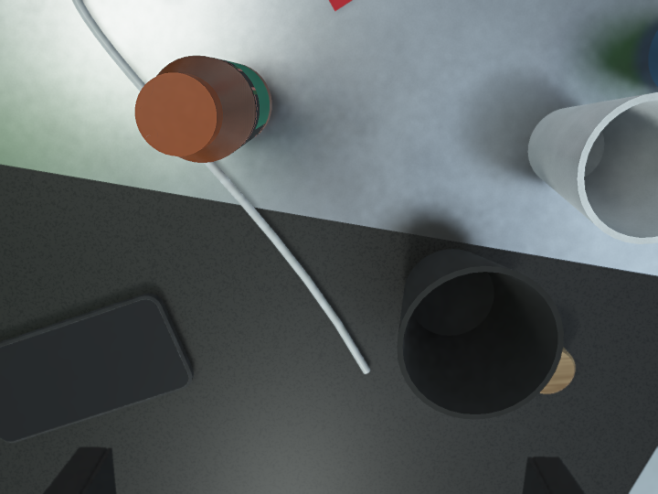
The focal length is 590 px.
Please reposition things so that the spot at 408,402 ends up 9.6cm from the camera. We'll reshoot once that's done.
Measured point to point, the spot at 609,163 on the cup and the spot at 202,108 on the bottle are 24.4cm apart.
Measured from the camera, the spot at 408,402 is 39.9cm away.
